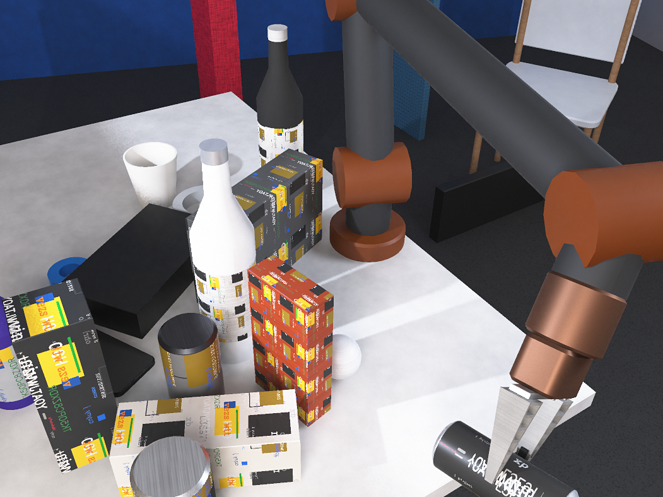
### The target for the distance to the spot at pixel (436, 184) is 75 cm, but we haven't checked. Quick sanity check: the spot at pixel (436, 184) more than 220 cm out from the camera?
Yes.

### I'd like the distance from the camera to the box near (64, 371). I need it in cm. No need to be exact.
65 cm.

